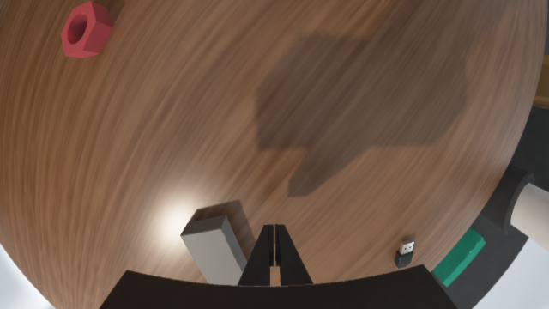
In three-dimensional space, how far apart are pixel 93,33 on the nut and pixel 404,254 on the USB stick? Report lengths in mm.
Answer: around 303 mm
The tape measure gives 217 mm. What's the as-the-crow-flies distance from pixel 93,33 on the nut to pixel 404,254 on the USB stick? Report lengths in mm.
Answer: 217 mm
